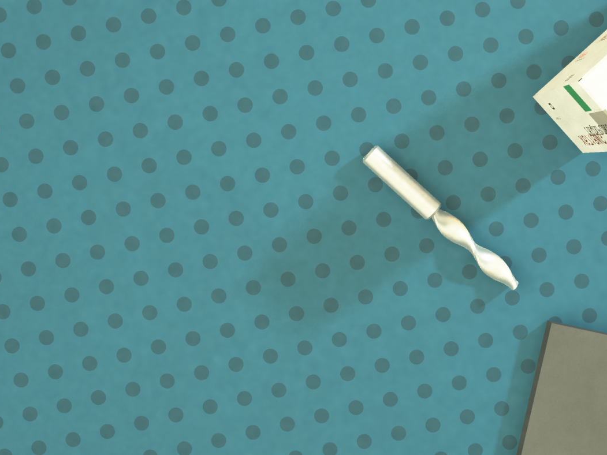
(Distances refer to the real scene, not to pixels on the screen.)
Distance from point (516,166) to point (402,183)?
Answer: Around 4.7 cm.
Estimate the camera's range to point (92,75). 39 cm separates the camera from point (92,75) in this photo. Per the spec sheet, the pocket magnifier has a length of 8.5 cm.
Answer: That's 39 cm.
